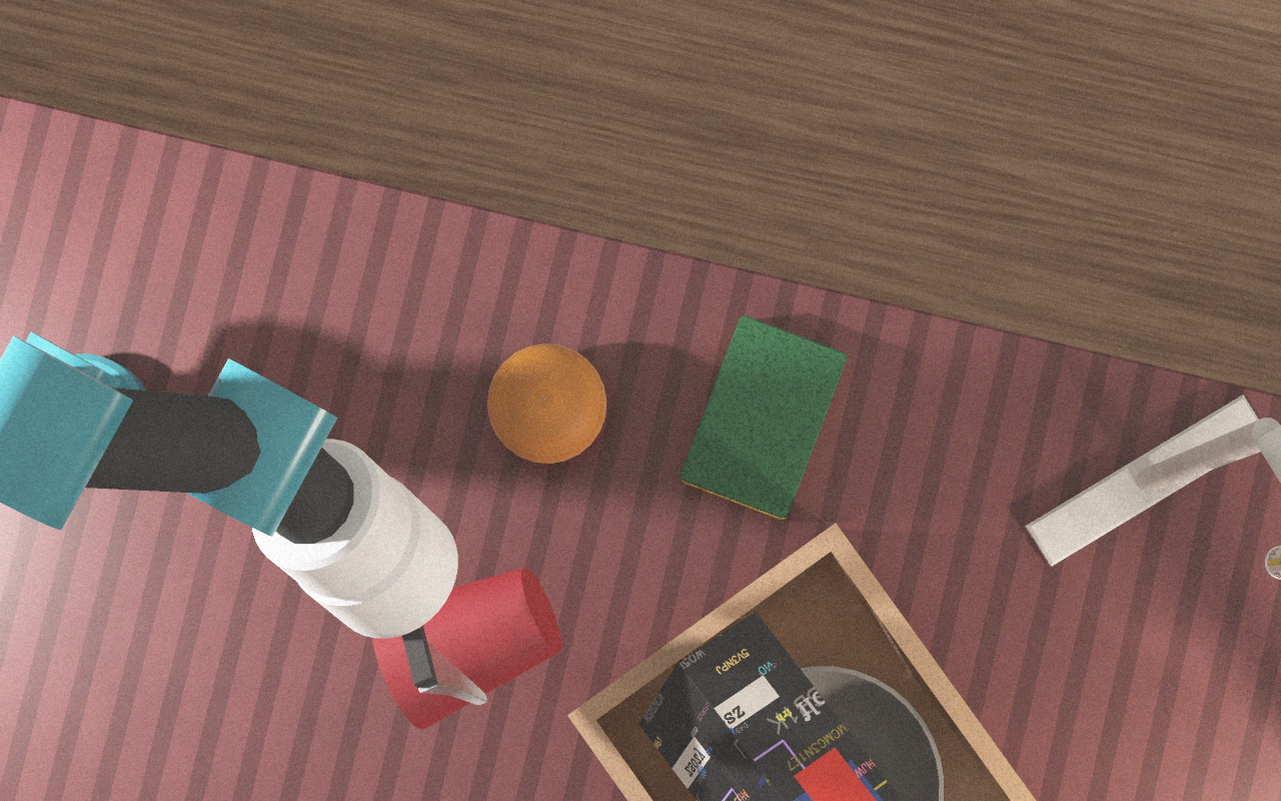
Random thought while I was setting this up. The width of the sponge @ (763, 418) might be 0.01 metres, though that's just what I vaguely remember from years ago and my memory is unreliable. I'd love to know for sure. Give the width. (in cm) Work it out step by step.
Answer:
Depth ≈ 181.5 cm
Opposite edges: (710, 397), (817, 438)
Span in pixels = √((817 - 710)² + (438 - 397)²) = 115 px
Focal length ≈ 2900 px
Physical span = depth × span in pixels / focal length = 181.5 × 115 / 2900 = 7.2 cm
